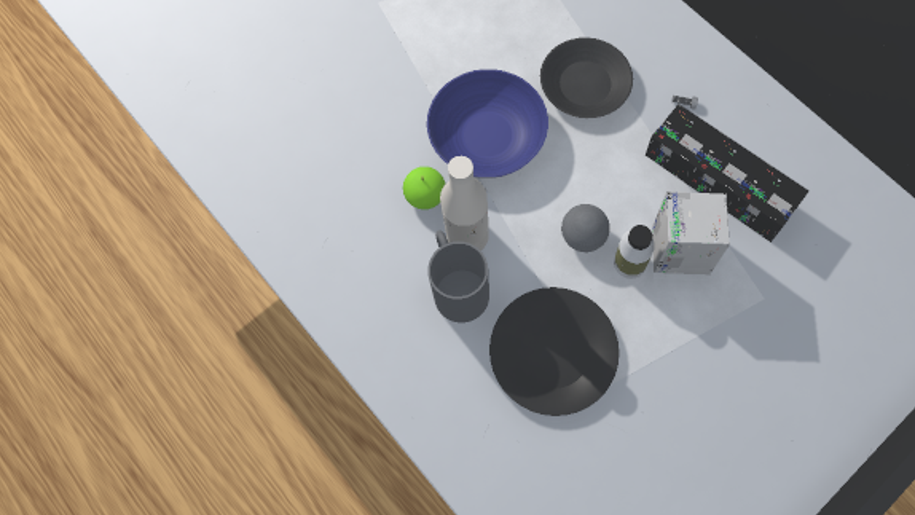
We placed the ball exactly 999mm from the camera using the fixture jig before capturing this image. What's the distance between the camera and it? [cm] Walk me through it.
Distance = 99.9 cm (from the question)
Answer: 99.9 cm
